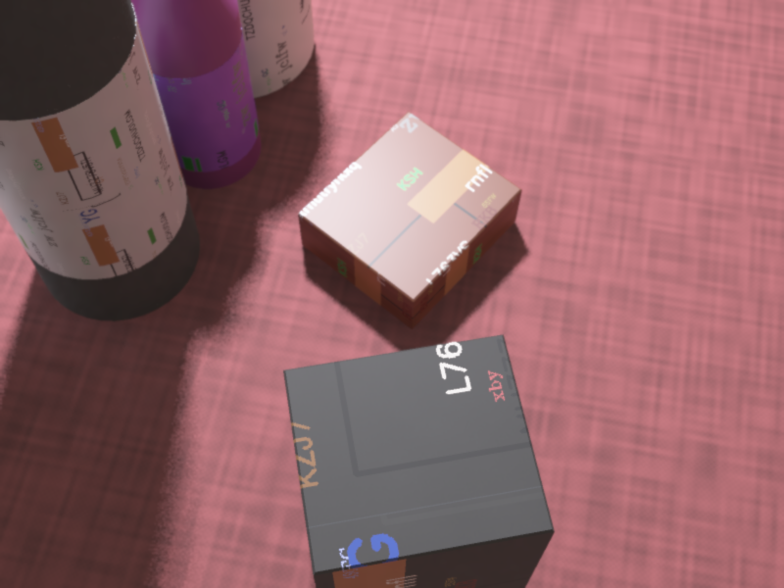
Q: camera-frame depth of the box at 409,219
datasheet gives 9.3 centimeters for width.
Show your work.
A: Physical size = 9.3 cm (as stated)
Opposite edges: (347, 279), (468, 152)
Apparent size = sqrt((468 - 347)**2 + (279 - 152)**2) = 175 px
Focal length ~ 1050 px
Depth = focal length * physical size / apparent size = 1050 * 9.3 / 175 = 55.8 cm
